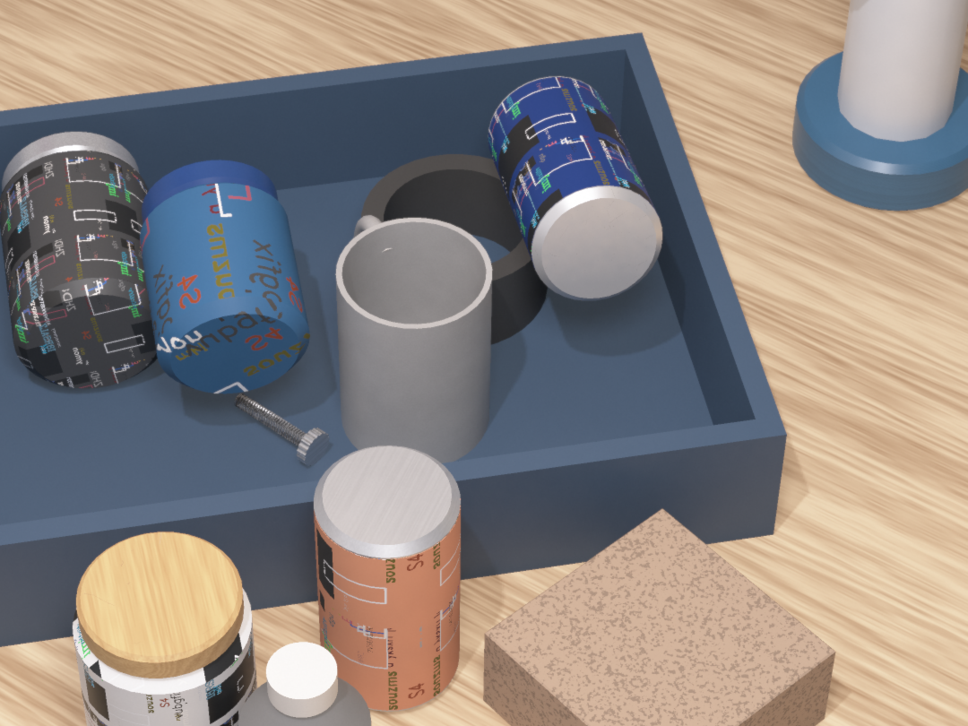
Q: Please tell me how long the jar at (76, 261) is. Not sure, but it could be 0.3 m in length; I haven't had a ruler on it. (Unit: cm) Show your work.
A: Depth ≈ 148.7 cm
Edges: (68, 132), (83, 387)
Size in the image = √((83 − 68)² + (387 − 132)²) = 255 px
Focal length ≈ 2860 px
True size = depth × size in the image / focal length = 148.7 × 255 / 2860 = 13.3 cm
